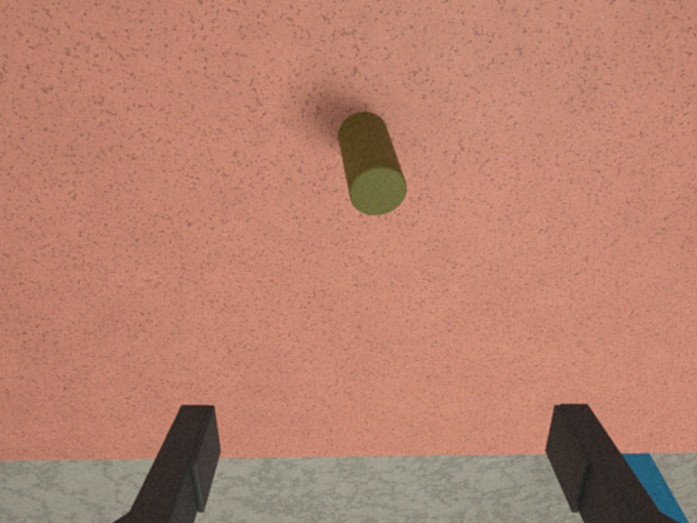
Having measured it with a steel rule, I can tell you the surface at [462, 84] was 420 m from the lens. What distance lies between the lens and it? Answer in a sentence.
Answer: About 416 mm, going by the photo. Is 420 m a typo?
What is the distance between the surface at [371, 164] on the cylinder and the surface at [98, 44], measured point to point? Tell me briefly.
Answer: Close to 201 mm.
